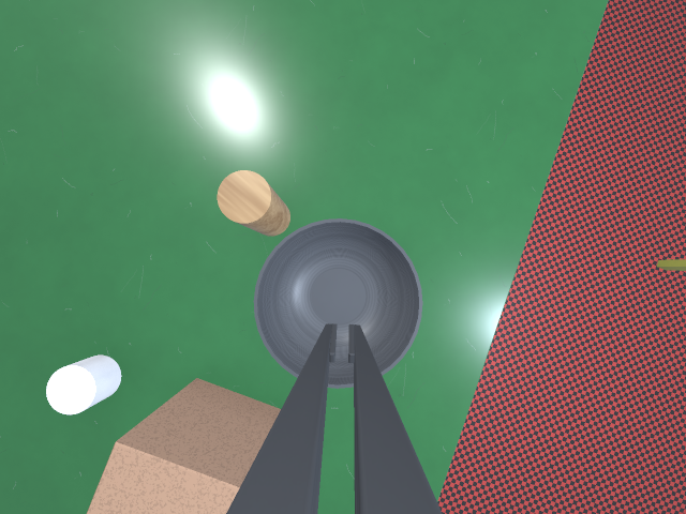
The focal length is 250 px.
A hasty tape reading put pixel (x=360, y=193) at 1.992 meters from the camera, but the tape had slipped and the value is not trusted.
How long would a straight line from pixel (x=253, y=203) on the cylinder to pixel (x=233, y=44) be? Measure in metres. 0.22 metres.
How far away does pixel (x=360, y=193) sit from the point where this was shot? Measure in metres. 0.277 metres.
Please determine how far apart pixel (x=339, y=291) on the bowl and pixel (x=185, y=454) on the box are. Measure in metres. 0.172 metres.
